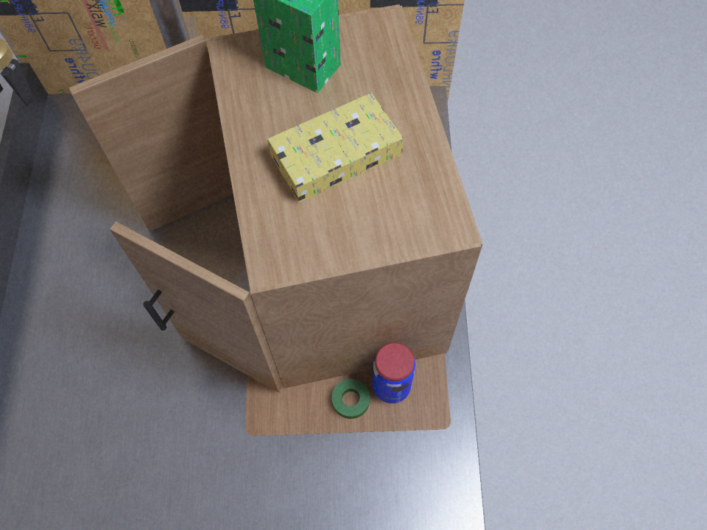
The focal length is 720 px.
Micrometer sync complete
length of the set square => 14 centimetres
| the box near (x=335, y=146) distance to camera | 97 centimetres |
